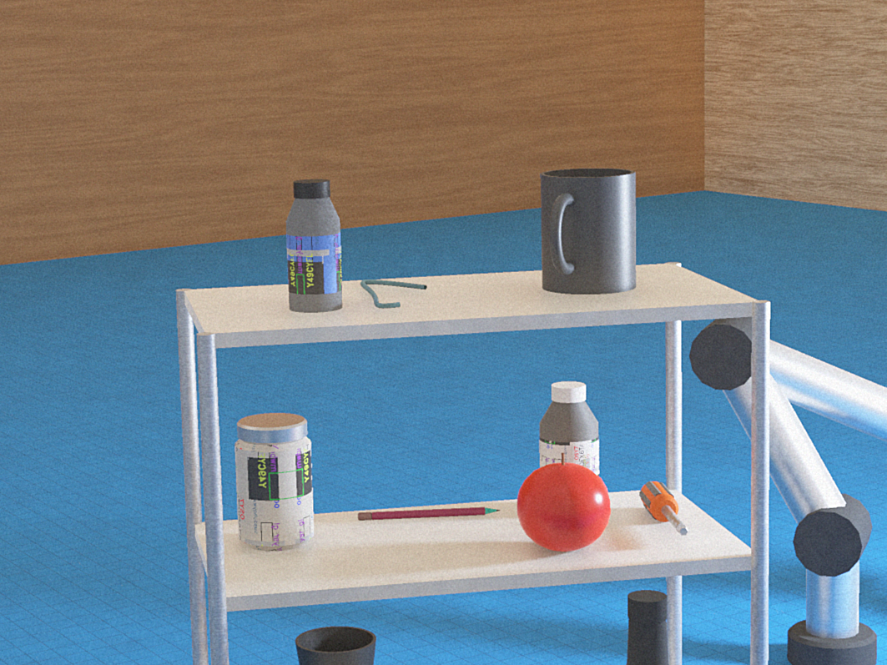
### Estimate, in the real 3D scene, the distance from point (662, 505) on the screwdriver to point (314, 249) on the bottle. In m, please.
about 0.39 meters

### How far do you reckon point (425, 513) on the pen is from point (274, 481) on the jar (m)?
about 0.17 meters

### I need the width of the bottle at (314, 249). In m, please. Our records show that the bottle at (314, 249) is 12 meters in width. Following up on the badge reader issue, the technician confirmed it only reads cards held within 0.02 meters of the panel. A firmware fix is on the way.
12 meters can't be right. It looks like about 0.04 meters.

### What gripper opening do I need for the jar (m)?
about 0.06 meters

